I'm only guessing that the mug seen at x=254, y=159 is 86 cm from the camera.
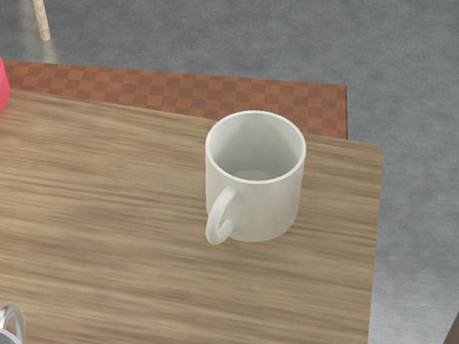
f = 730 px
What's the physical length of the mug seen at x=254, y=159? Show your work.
Depth ≈ 64.8 cm
Endpoints: (255, 110), (256, 241)
Size in pixels = √((256 − 255)² + (241 − 110)²) = 131 px
Physical size = depth × size in pixels ÷ focal length = 64.8 × 131 ÷ 730 = 11.6 cm
